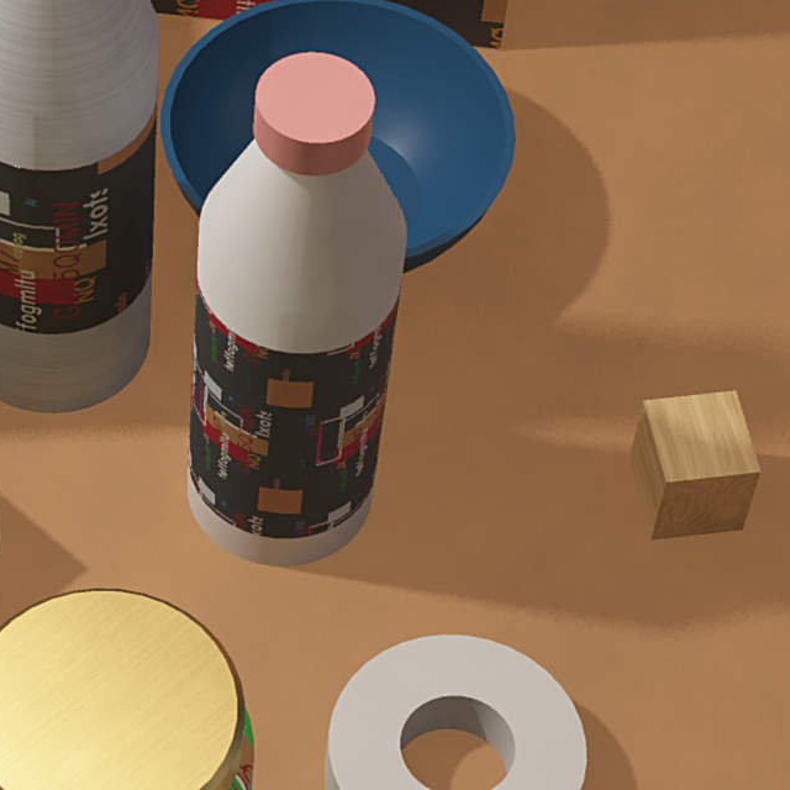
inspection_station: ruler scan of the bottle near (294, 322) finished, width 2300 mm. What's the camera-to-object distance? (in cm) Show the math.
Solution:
2300 mm can't be right, so I'll go by the picture.
True size ~ 5.4 cm
Edges: (196, 297), (395, 321)
Size in pixels = sqrt((395 - 196)**2 + (321 - 297)**2) = 200 px
Focal length ~ 3140 px
Depth = focal length * true size / size in pixels = 3140 * 5.4 / 200 = 84.8 cm
